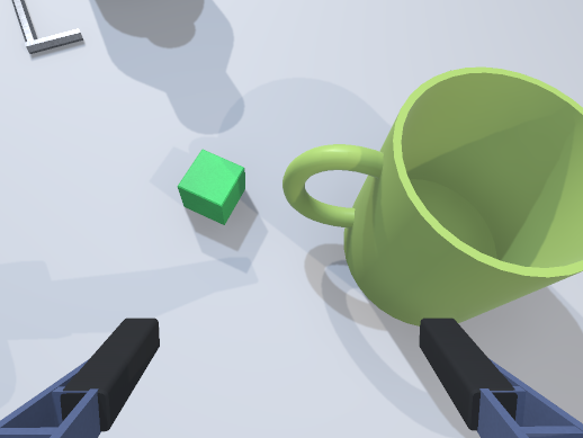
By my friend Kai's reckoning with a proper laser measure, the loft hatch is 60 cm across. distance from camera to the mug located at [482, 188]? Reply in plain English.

The camera sees the mug located at [482, 188] at a depth of 22.8 cm.

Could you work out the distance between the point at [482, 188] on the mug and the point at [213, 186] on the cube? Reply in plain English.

The segment joining the point at [482, 188] on the mug and the point at [213, 186] on the cube has a length of 14.2 cm.

